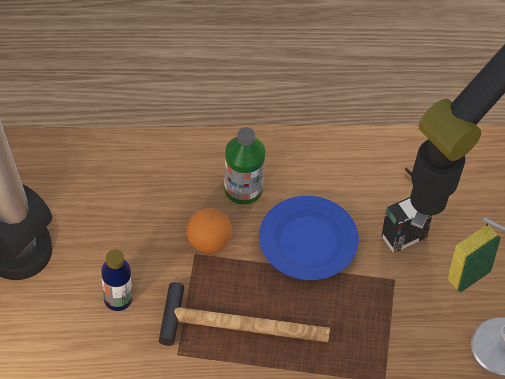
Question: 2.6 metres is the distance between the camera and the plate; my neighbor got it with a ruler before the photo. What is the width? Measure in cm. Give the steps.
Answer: Distance from the camera = 260.0 cm, as given
Endpoints: (259, 237), (358, 237)
Size in pixels = 358 - 259 = 99 px
Focal length ~ 1670 px
Actual size = distance from the camera * size in pixels / focal length = 260.0 * 99 / 1670 = 15.4 cm
